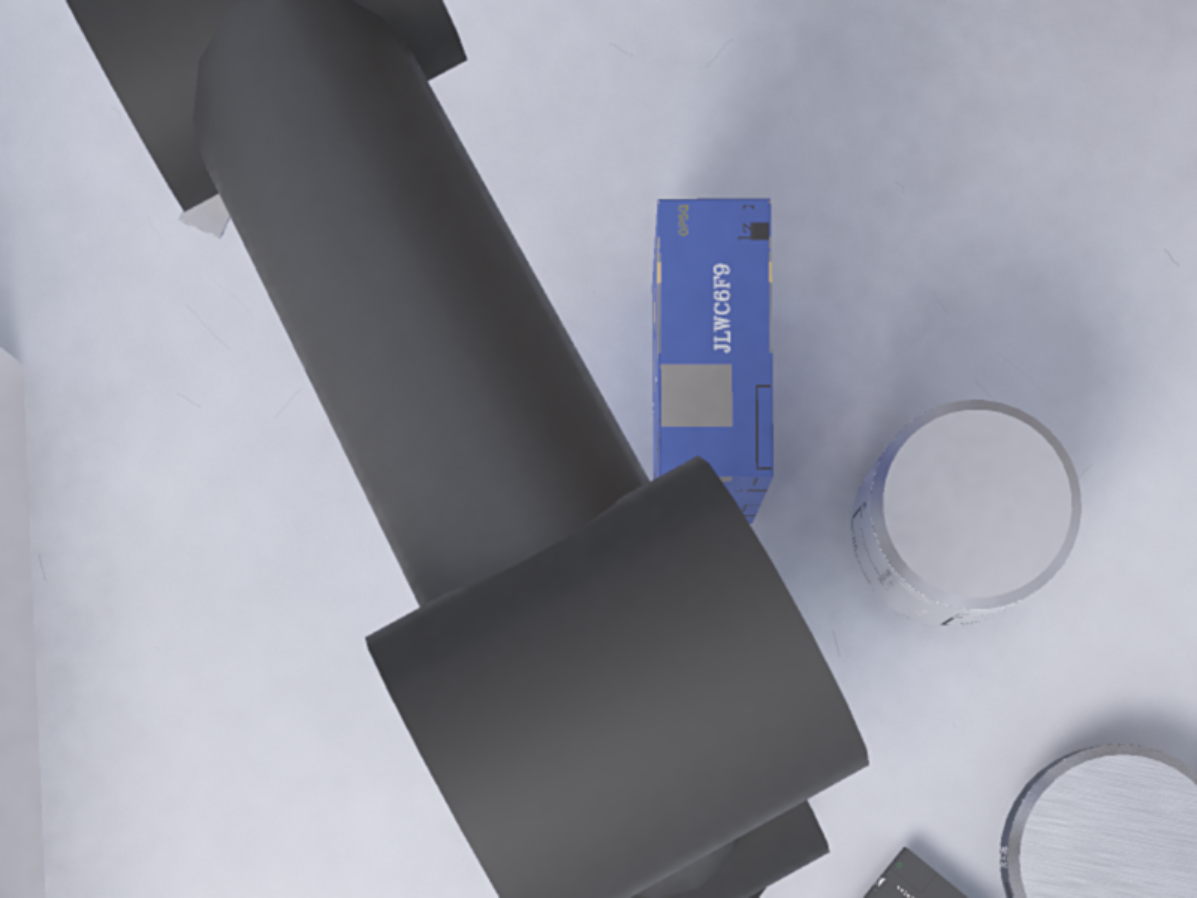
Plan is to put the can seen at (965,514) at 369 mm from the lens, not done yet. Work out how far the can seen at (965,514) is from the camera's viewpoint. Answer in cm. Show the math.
Real size ≈ 7.3 cm
Edge pixels: (910, 423), (1017, 601)
Size in pixels = sqrt((1017 - 910)^2 + (601 - 423)^2) = 208 px
Focal length ≈ 3360 px
Depth = focal length * real size / size in pixels = 3360 * 7.3 / 208 = 117.9 cm
